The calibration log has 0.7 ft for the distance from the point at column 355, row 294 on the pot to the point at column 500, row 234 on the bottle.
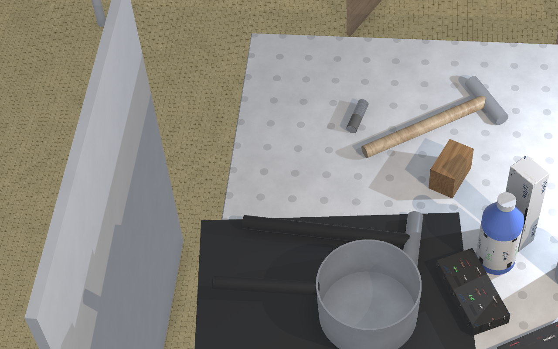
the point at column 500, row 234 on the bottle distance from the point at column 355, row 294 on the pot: 0.7 ft
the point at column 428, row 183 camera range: 5.3 ft
